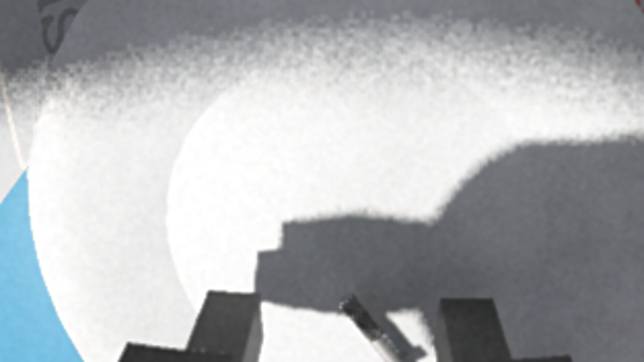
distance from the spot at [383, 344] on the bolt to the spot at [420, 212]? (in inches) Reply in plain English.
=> The 3D distance between the spot at [383, 344] on the bolt and the spot at [420, 212] comes to 1.4 inches.
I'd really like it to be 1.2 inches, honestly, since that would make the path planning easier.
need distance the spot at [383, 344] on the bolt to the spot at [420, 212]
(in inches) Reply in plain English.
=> The distance from the spot at [383, 344] on the bolt to the spot at [420, 212] is 1.4 inches.
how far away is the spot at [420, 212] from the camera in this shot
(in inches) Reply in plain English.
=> The spot at [420, 212] has a depth from the camera of 5 inches.
